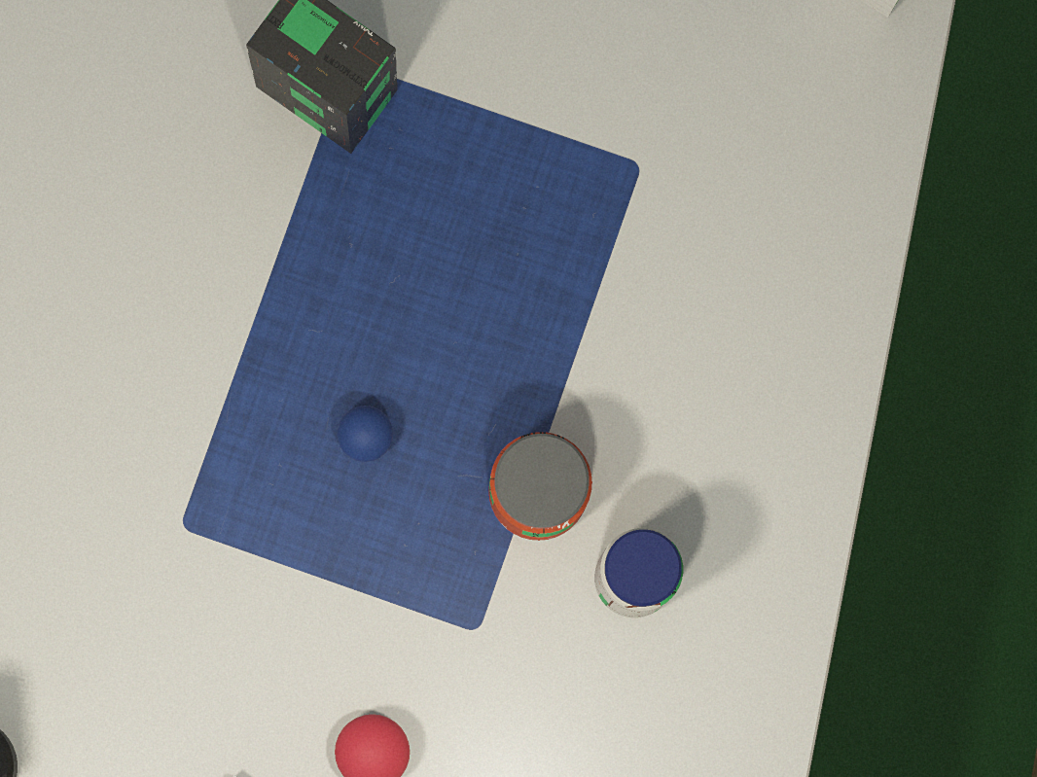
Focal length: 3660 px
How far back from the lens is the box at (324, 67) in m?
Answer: 2.67 m
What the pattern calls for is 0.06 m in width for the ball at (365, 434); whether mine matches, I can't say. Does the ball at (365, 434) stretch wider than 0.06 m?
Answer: no
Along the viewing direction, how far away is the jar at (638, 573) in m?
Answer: 2.66 m
